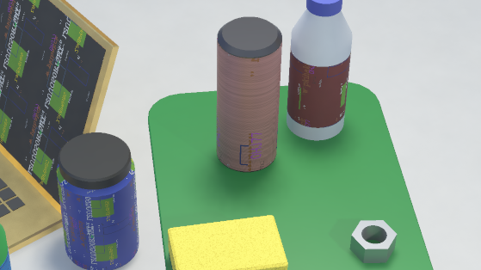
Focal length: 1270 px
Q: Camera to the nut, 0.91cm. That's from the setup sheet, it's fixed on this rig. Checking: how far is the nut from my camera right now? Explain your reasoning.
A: 0.91cm can't be right, so I'll go by the picture.
True size: about 3.5 cm
Edges: (351, 241), (395, 241)
Apparent size = 395 - 351 = 44 px
Distance from the camera = focal length * true size / apparent size = 1270 * 3.5 / 44 = 101.0 cm
